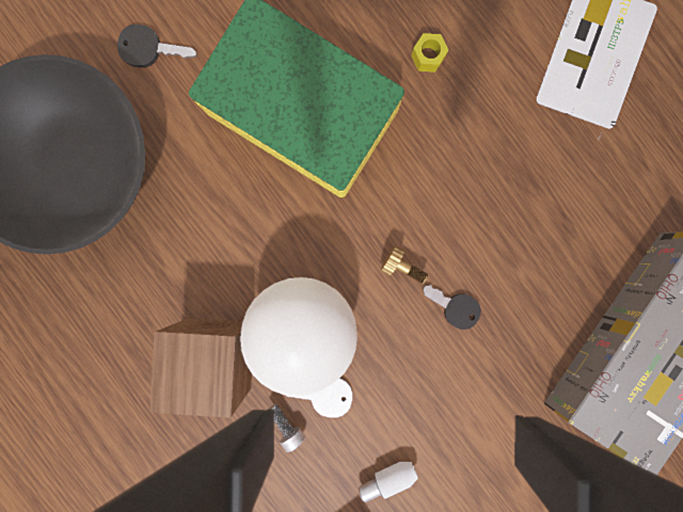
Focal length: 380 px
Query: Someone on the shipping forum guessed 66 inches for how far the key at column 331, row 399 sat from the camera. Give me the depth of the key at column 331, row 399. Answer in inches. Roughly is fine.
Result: 10 inches.
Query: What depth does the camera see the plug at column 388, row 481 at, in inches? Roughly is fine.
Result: 9 inches.
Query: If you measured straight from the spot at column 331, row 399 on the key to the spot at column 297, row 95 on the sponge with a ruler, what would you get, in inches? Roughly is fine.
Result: 8 inches.
